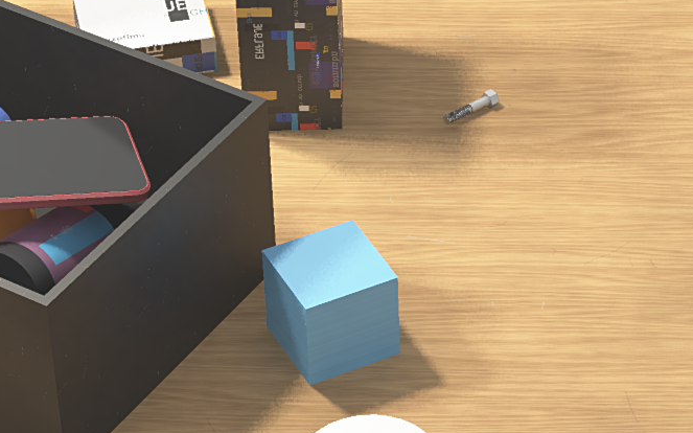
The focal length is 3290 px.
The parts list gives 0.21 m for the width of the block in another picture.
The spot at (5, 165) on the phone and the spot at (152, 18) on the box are 0.26 m apart.
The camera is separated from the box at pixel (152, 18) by 2.02 m.
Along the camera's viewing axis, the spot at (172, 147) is 1.86 m out.
